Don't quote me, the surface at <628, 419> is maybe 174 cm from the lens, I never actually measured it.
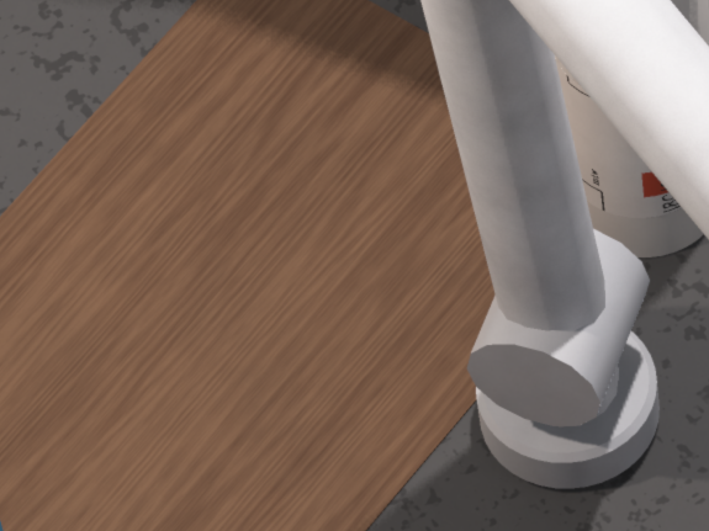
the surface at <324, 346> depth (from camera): 308 cm
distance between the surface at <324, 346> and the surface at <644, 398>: 20 cm
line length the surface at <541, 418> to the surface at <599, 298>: 8 cm
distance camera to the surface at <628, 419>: 299 cm
